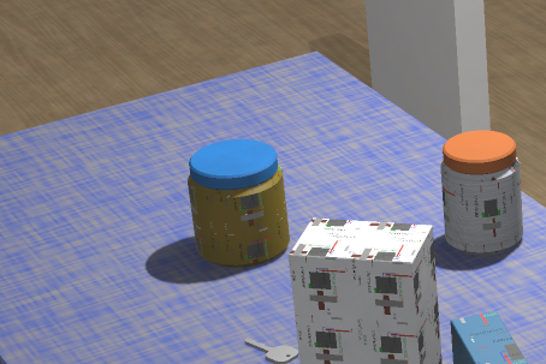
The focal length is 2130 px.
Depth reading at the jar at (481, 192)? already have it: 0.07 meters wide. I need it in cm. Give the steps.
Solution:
Physical span = 7.0 cm (from the question)
Edges: (443, 194), (520, 191)
Span in pixels = √((520 − 443)² + (194 − 191)²) = 77 px
Distance = focal length × physical span ÷ span in pixels = 2130 × 7.0 ÷ 77 = 193.6 cm
